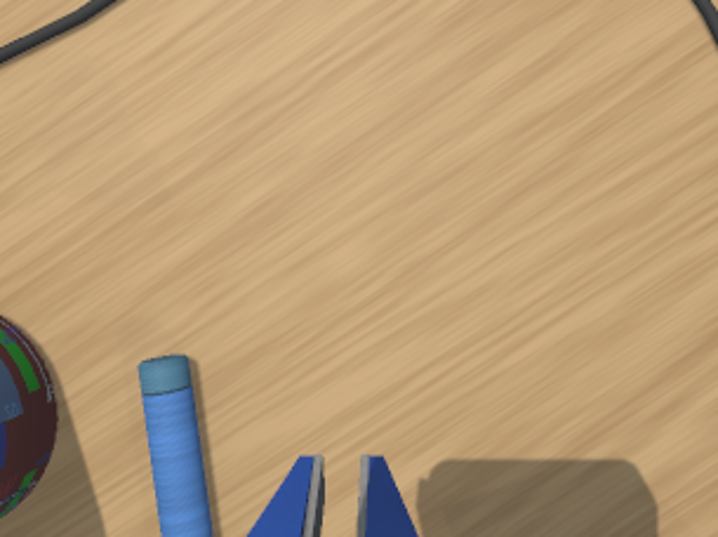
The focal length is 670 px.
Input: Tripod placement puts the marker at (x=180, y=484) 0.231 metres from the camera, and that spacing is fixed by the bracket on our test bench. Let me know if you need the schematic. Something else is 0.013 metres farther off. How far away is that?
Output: 0.244 metres
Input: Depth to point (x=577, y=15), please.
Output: 0.233 metres
